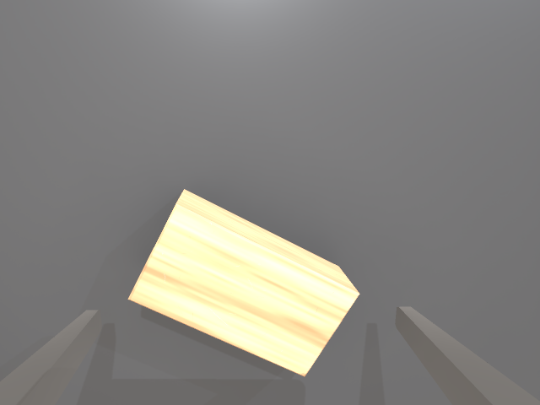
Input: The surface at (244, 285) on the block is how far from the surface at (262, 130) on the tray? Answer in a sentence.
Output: The direct distance between the surface at (262, 130) on the tray and the surface at (244, 285) on the block works out to 2.2in.
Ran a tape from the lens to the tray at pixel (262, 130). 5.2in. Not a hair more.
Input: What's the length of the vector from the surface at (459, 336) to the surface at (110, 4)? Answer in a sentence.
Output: Going straight from the surface at (459, 336) to the surface at (110, 4) covers 7.8in.
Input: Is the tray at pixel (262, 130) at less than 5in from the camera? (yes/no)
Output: No.
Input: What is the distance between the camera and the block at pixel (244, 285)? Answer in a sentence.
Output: Measured from the camera, the block at pixel (244, 285) is 4.7in away.
